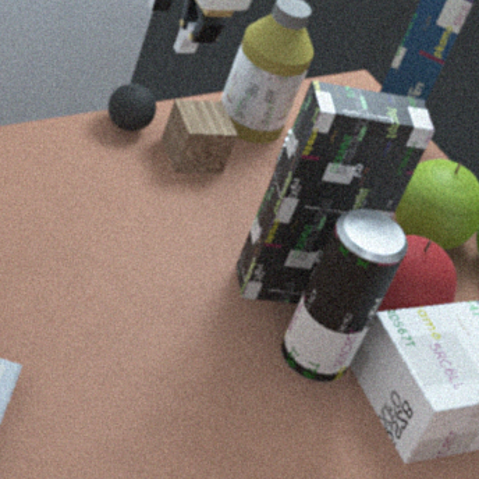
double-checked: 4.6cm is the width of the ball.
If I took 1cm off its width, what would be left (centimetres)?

3.6cm

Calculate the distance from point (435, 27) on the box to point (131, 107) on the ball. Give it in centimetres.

33.4cm

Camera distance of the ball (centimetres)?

143.2cm

